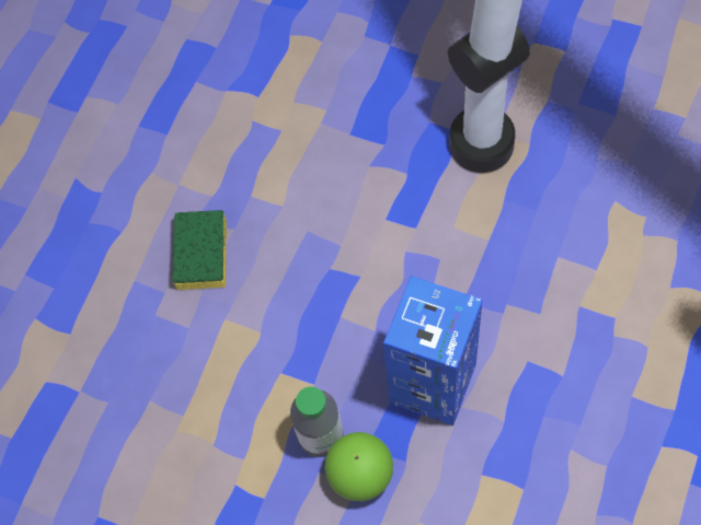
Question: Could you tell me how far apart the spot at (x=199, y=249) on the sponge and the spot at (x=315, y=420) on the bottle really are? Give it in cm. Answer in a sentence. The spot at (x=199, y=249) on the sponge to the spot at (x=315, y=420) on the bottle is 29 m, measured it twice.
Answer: It looks closer to 28.6 centimetres, so I'd double-check that 29 m.

